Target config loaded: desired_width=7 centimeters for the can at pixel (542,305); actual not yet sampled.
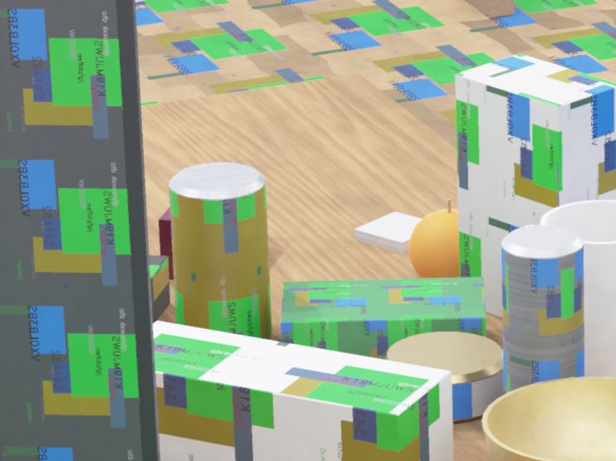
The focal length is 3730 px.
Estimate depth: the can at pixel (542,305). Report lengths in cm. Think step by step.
Real size ≈ 5.3 cm
Edges: (502, 309), (583, 308)
Apparent size = √((583 - 502)² + (309 - 308)²) = 81 px
Depth = focal length · real size / apparent size = 3730 · 5.3 / 81 = 244.1 cm
